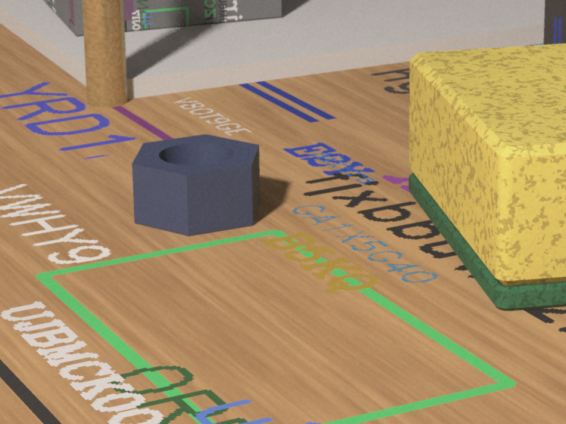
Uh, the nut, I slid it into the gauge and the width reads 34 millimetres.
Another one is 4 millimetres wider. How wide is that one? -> That comes to 38 millimetres.
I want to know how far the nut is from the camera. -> 515 millimetres from the camera.
